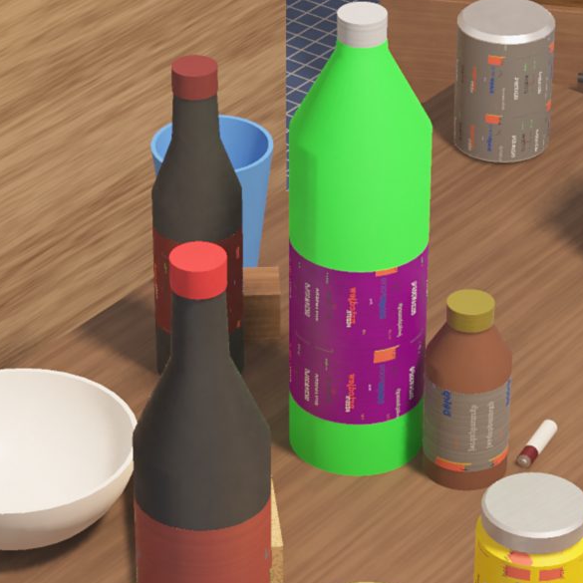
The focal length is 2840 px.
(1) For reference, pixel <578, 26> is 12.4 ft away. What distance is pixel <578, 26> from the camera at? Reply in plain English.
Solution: 12.4 ft, going by the figure you gave.
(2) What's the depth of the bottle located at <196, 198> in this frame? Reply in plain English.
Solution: It's 7.2 ft away.
